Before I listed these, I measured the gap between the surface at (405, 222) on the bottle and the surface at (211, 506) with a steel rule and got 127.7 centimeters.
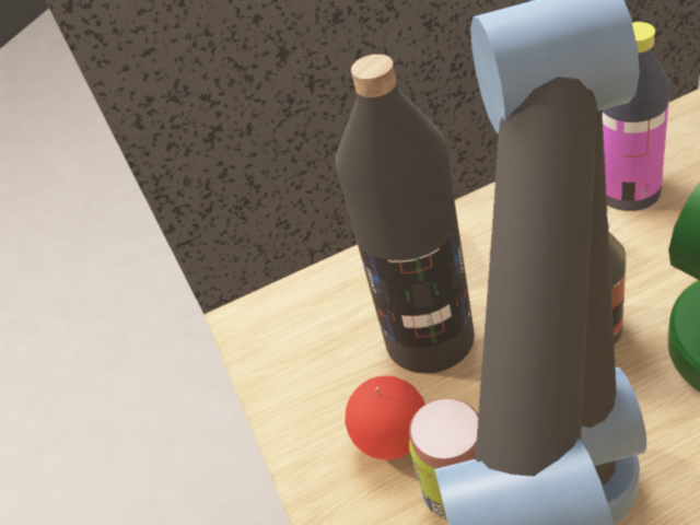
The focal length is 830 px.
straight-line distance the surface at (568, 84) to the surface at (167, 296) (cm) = 190.4
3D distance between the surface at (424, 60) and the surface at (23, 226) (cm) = 188.6
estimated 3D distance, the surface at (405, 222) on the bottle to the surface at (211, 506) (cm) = 127.7
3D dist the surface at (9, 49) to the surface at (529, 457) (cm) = 352.7
